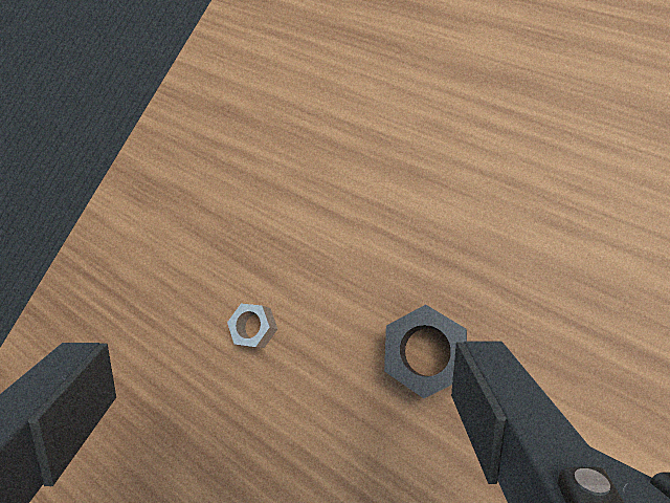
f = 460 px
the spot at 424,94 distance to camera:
0.232 m
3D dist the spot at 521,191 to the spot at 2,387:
0.296 m
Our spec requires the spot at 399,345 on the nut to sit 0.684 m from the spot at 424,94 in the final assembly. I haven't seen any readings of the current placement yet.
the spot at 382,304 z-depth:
0.212 m
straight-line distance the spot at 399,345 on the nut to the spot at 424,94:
0.125 m
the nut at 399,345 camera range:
0.189 m
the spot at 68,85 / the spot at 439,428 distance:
1.805 m
